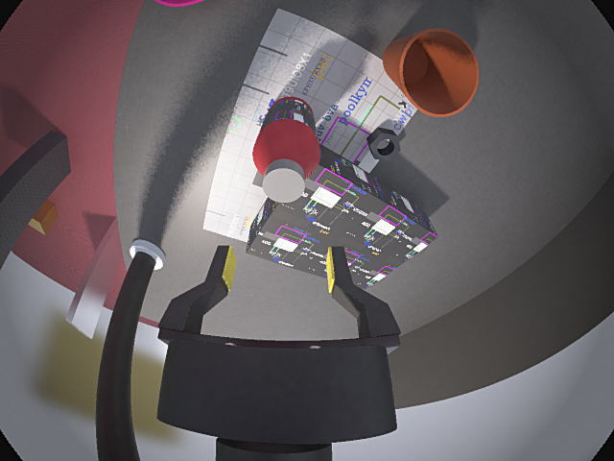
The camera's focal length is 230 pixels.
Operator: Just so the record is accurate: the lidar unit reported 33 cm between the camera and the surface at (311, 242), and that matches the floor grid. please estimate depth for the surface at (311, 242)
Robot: 33 cm
